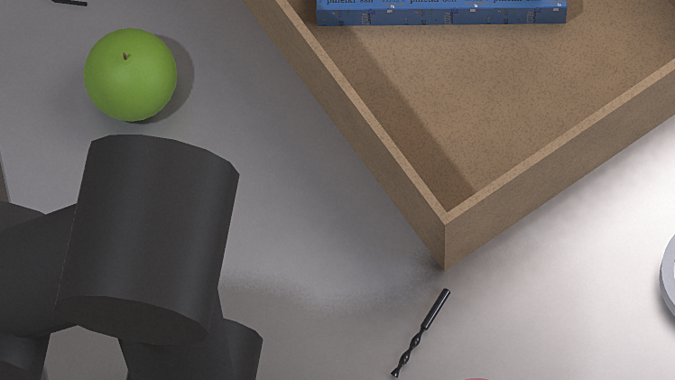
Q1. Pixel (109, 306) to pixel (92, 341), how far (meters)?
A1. 0.6 meters

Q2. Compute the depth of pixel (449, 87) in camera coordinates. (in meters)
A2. 2.2 meters

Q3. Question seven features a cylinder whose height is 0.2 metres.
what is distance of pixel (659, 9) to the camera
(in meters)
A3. 2.22 meters

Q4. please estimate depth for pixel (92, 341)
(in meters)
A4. 2.15 meters

